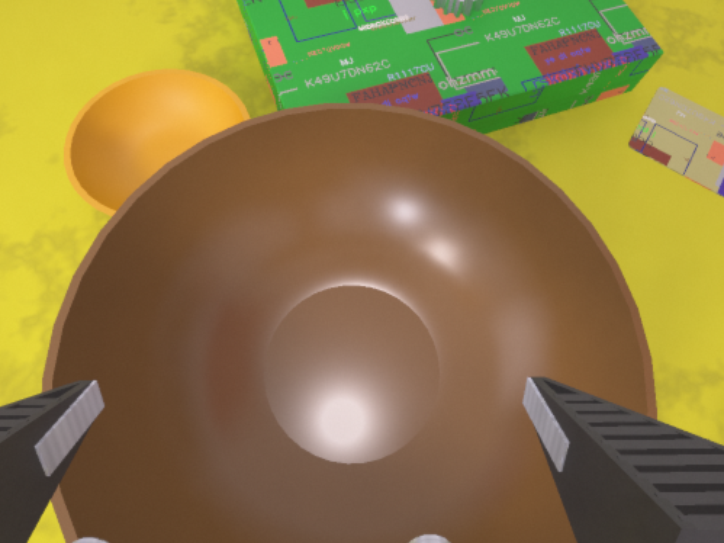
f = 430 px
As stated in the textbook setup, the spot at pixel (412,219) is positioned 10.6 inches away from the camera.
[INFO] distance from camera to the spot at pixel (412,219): 10.6 inches
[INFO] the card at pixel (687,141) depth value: 13.3 inches
